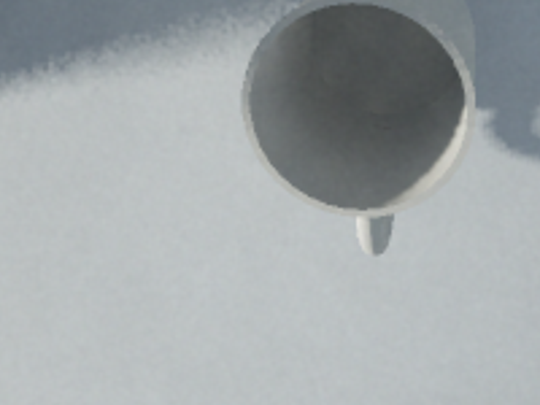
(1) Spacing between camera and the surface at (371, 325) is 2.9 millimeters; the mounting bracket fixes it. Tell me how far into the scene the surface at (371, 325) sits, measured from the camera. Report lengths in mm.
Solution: About 395 millimeters, going by the photo. Is 2.9 millimeters a typo?
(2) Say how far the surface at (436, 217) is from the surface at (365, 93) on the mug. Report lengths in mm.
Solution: 76 millimeters
